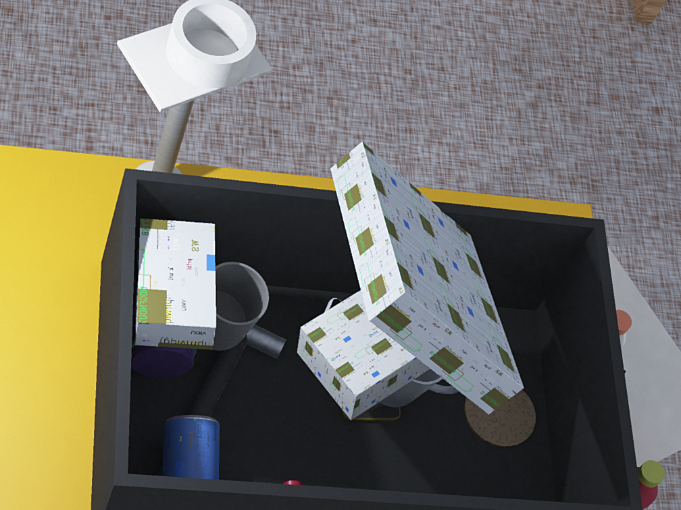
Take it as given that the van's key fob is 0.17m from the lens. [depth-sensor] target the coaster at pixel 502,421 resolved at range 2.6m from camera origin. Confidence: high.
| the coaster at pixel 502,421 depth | 2.6m |
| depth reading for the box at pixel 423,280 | 2.19m |
